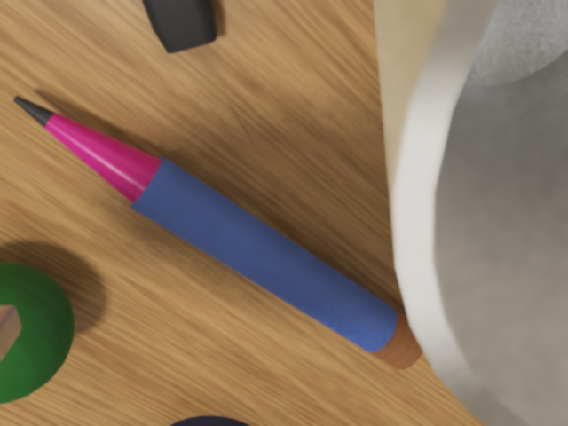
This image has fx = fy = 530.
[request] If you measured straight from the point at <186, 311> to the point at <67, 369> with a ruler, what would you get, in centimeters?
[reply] Around 5.3 centimeters.
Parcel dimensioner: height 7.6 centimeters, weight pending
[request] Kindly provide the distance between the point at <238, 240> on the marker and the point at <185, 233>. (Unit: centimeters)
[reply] Around 1.4 centimeters.
